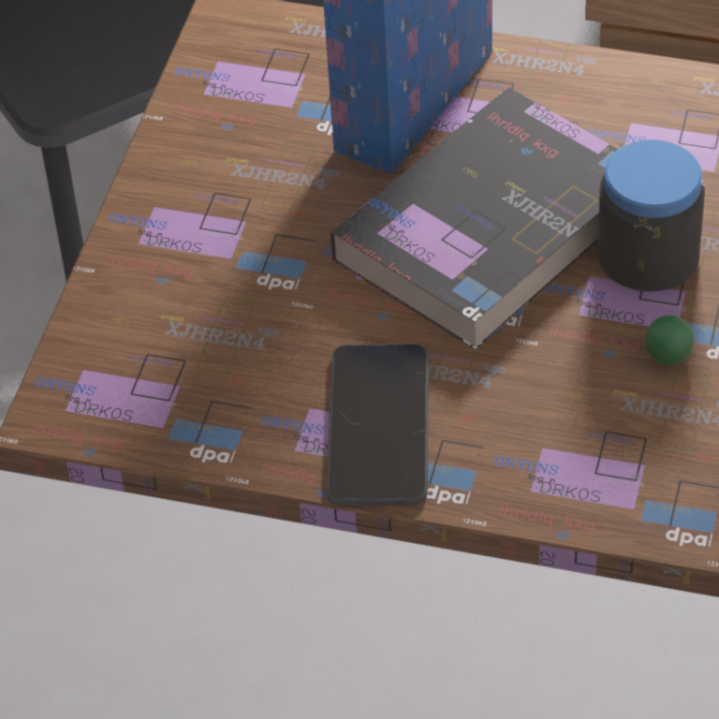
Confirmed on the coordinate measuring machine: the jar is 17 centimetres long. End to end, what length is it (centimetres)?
17 centimetres
